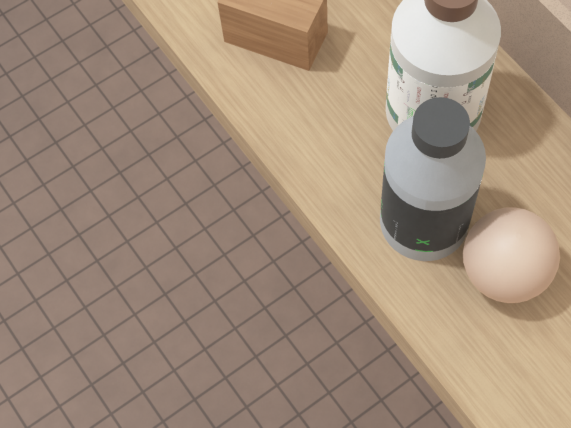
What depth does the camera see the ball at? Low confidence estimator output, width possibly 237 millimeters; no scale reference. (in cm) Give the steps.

Physical span ≈ 5.5 cm
Edge pixels: (477, 289), (545, 221)
Span in pixels = √((545 − 477)² + (289 − 221)²) = 96 px
Focal length ≈ 1080 px
Depth = focal length × physical span / span in pixels = 1080 × 5.5 / 96 = 61.9 cm
